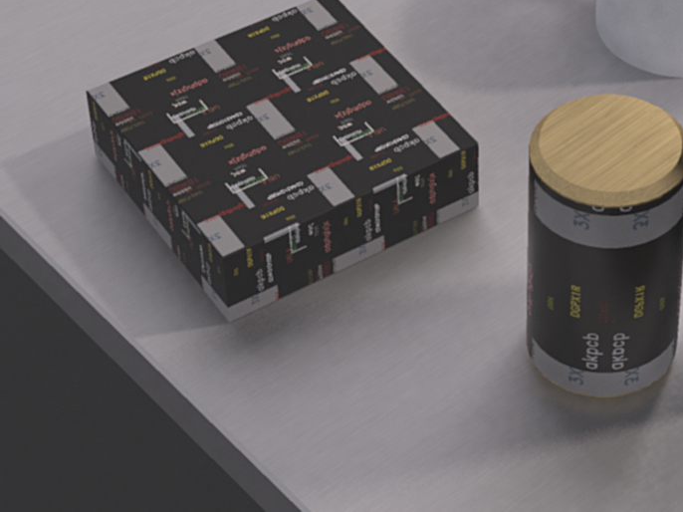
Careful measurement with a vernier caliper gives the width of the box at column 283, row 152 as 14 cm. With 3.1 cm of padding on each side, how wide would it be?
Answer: 20.2 cm
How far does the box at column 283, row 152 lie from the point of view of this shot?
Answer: 105.6 cm
